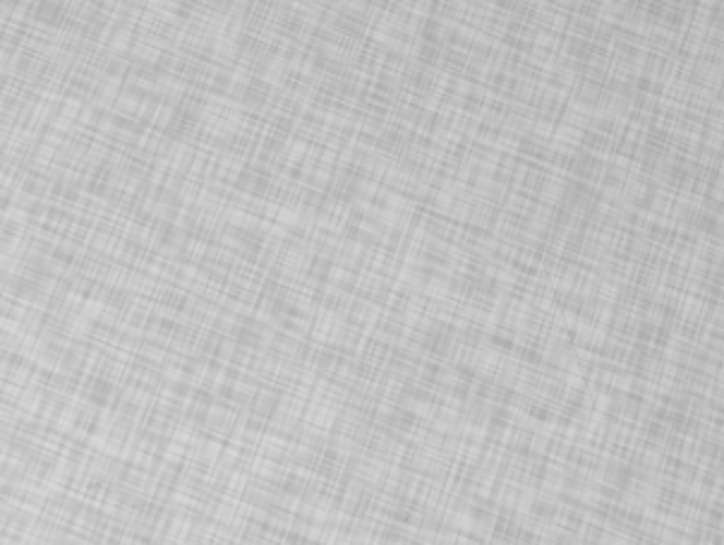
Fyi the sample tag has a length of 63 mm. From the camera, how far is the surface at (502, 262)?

approximately 364 mm

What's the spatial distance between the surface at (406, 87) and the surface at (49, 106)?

approximately 117 mm

